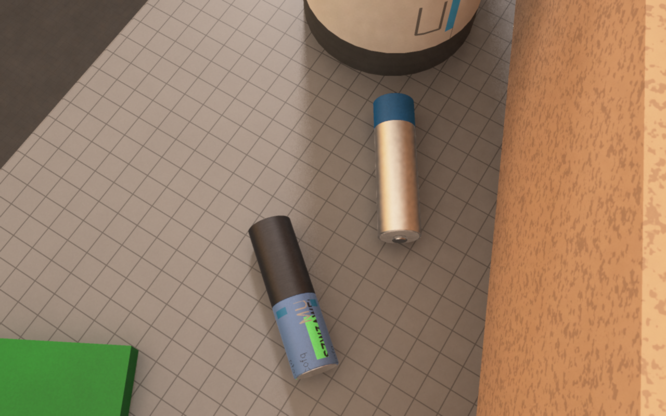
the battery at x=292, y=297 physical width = 1.4 centimetres
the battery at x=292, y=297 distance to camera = 20.9 centimetres
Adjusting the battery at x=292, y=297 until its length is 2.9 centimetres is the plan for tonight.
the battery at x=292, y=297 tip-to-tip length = 5.1 centimetres
